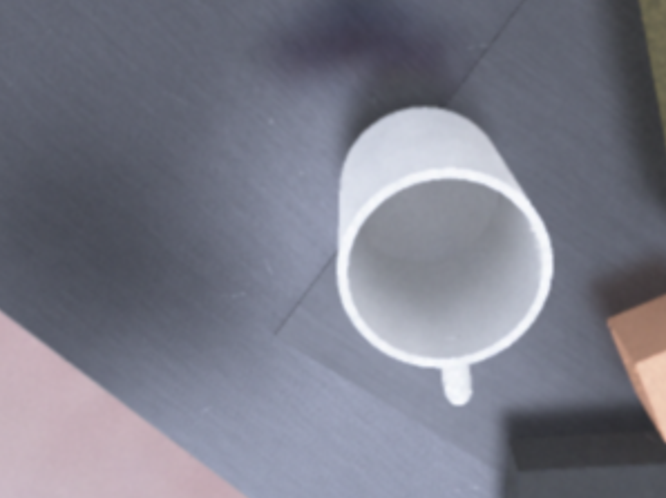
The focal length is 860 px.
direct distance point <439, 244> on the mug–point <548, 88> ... 0.085 m.
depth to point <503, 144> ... 0.384 m.
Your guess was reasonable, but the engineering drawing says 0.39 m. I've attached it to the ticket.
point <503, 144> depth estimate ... 0.39 m.
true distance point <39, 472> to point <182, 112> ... 0.543 m.
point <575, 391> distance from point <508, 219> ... 0.119 m.
